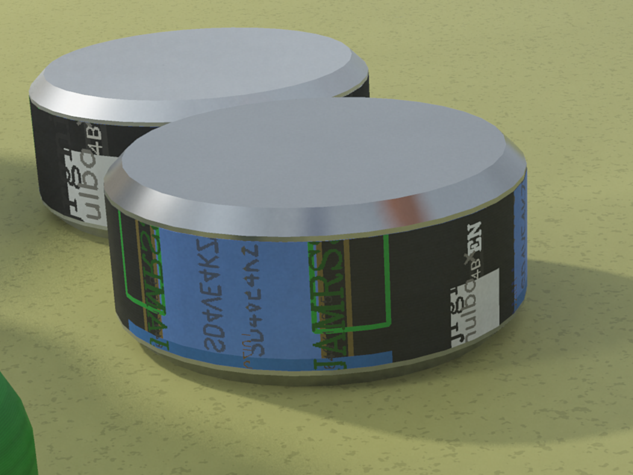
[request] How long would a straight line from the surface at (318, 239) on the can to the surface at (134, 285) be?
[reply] Approximately 4.3 centimeters
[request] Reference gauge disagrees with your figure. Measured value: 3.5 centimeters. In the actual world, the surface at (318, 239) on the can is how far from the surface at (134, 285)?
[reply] 3.5 centimeters
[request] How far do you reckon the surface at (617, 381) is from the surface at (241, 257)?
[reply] Approximately 5.9 centimeters
